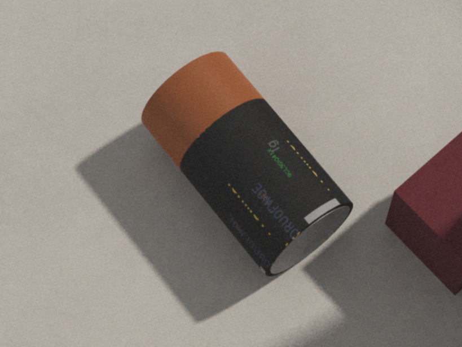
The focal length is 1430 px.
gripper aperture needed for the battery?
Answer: 3.2 centimetres
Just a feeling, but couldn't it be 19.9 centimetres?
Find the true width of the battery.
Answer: 3.2 centimetres
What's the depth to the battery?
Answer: 40.8 centimetres
